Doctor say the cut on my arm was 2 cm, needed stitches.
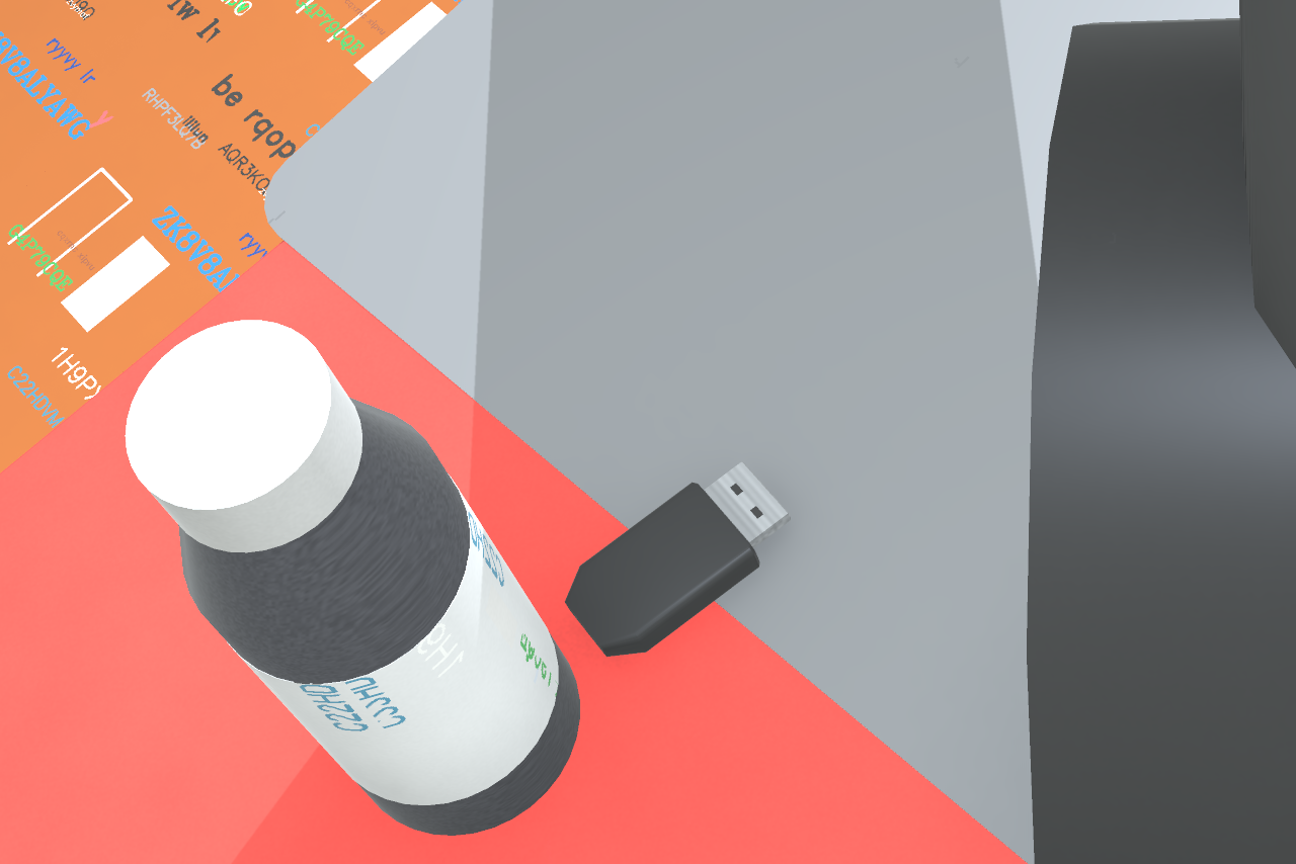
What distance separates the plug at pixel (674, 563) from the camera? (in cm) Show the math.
True span ≈ 4.1 cm
Edge pixels: (585, 629), (769, 491)
Apparent span = √((769 - 585)² + (629 - 491)²) = 230 px
Focal length ≈ 2400 px
Depth = focal length · true span / apparent span = 2400 · 4.1 / 230 = 42.8 cm
